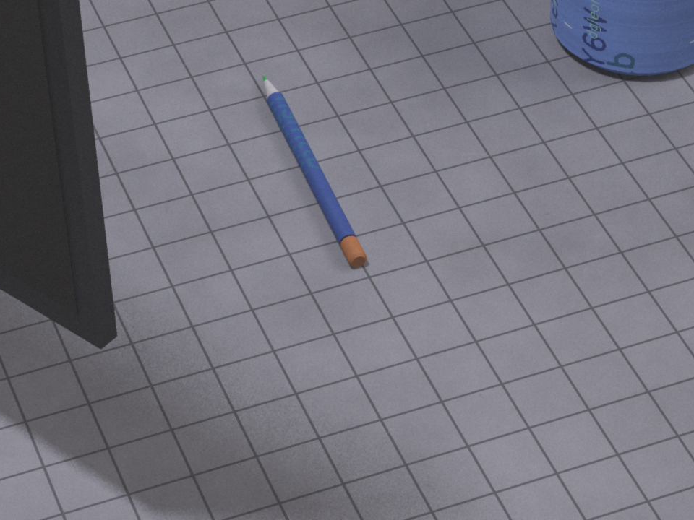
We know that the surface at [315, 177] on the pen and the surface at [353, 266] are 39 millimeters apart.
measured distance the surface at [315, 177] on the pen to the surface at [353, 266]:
39 millimeters
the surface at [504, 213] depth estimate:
763 millimeters
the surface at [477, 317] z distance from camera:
729 millimeters
